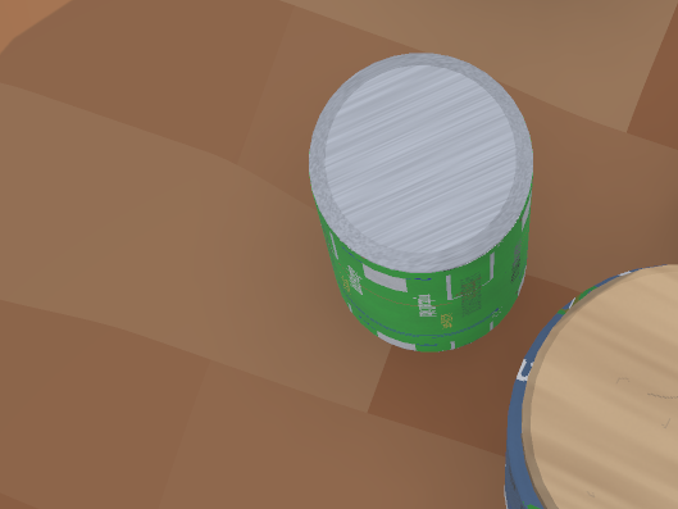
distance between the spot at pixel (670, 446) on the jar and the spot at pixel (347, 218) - 93 mm
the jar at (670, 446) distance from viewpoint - 722 mm
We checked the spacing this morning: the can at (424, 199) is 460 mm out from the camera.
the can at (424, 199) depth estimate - 460 mm
